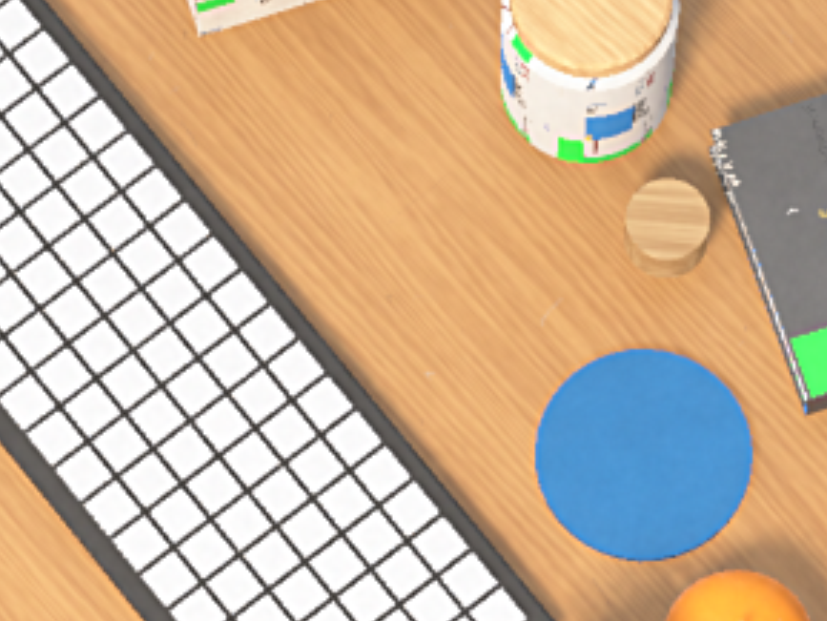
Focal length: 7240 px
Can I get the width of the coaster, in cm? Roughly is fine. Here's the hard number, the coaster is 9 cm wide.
9 cm
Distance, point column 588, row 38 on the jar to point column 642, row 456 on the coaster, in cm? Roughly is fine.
19 cm
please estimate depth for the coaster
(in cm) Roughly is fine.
303 cm
